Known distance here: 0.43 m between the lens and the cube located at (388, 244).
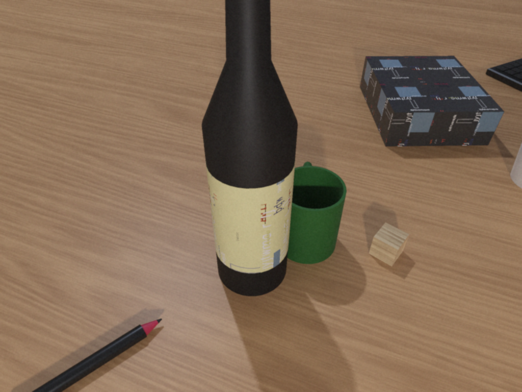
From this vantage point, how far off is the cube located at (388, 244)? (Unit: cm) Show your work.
Depth ≈ 43.0 cm (your figure)
There's nothing to calculate: the depth is 43.0 cm.
